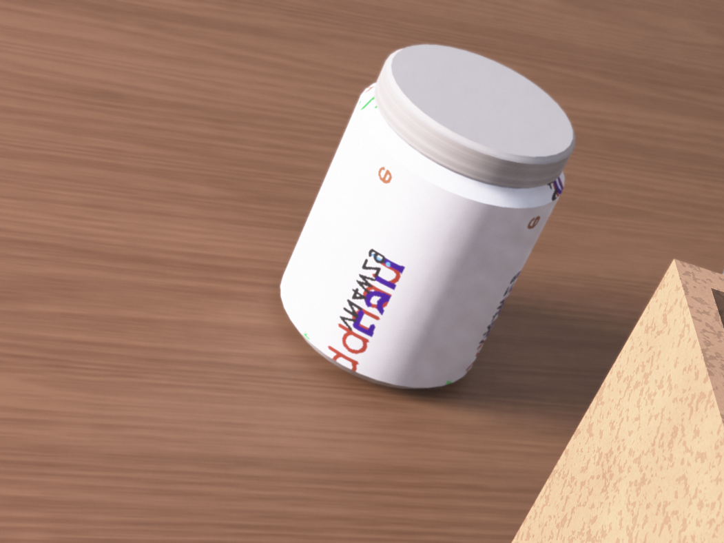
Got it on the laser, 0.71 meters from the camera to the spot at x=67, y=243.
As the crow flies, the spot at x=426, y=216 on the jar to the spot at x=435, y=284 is 0.03 meters.
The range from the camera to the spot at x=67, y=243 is 0.71 meters.
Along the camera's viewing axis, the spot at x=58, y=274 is 0.69 meters out.
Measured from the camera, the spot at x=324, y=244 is 0.69 meters away.
